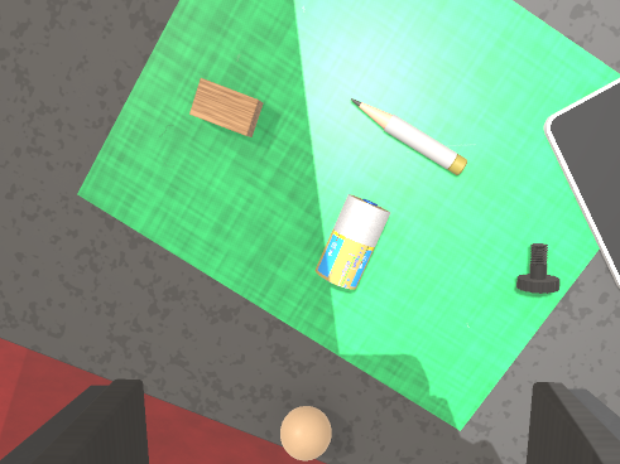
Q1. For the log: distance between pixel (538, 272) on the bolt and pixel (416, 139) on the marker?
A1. The 3D distance between pixel (538, 272) on the bolt and pixel (416, 139) on the marker comes to 12.9 centimetres.

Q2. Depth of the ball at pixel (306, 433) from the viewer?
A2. Along the camera's viewing axis, the ball at pixel (306, 433) is 35.5 centimetres out.

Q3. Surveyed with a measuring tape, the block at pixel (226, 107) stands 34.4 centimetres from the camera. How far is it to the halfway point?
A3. It works out to 17.2 centimetres.

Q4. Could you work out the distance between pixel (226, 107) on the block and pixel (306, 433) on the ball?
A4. The distance from pixel (226, 107) on the block to pixel (306, 433) on the ball is 24.1 centimetres.

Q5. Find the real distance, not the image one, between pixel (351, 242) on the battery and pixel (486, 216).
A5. Straight-line distance, pixel (351, 242) on the battery to pixel (486, 216): 10.6 centimetres.

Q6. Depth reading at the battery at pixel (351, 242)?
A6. The camera sees the battery at pixel (351, 242) at a depth of 33.6 centimetres.

